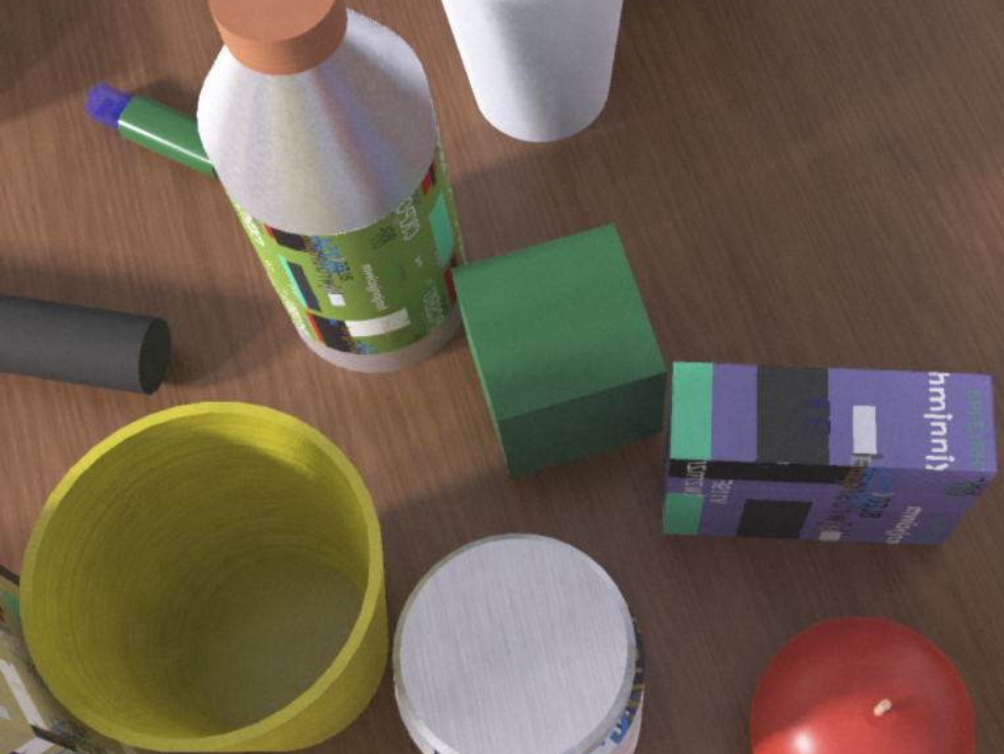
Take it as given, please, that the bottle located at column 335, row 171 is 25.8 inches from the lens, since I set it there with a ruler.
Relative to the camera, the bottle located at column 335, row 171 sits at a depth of 25.8 inches.
